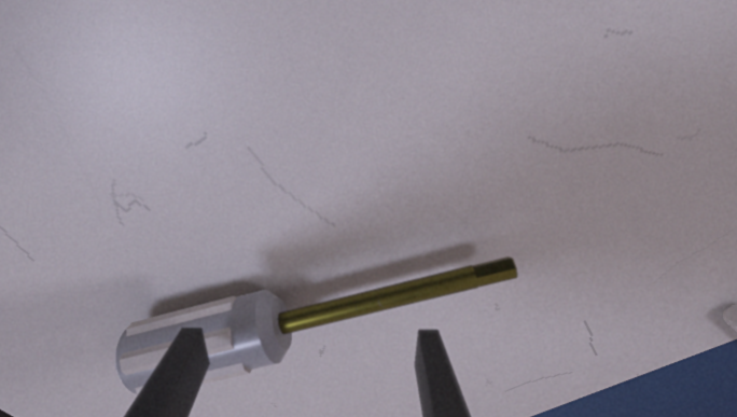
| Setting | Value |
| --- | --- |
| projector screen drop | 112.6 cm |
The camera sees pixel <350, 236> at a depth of 10.9 cm.
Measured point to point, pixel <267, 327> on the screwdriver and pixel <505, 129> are 7.5 cm apart.
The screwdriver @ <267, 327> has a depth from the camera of 10.1 cm.
